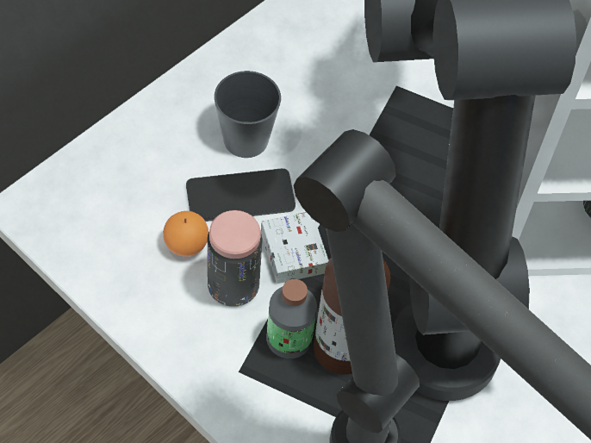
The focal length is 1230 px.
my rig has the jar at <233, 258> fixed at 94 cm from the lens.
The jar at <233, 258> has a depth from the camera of 94 cm.
